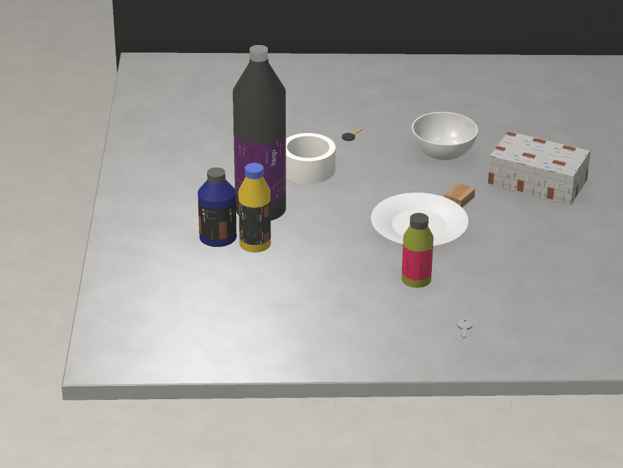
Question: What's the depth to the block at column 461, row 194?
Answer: About 2.95 metres from the camera.

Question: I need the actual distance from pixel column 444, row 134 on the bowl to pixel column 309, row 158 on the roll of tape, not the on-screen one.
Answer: approx 0.29 metres

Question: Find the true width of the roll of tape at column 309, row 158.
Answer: Maybe 0.09 metres.

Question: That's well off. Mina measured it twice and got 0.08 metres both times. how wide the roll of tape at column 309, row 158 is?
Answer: It's 0.08 metres, as stated.

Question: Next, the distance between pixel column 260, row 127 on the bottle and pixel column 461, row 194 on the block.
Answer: 0.36 metres

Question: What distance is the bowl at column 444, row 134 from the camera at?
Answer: The camera is 2.87 metres from the bowl at column 444, row 134.

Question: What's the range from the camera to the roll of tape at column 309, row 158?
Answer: 2.73 metres from the camera.

